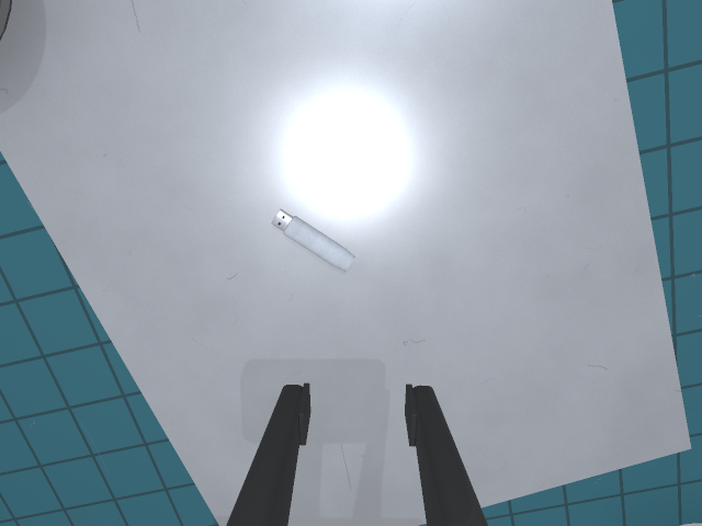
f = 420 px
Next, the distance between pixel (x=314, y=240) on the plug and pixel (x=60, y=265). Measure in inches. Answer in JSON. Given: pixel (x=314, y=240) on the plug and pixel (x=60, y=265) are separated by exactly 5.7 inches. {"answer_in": 5.7}
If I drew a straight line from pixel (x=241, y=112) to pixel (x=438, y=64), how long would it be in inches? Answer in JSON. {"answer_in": 3.9}
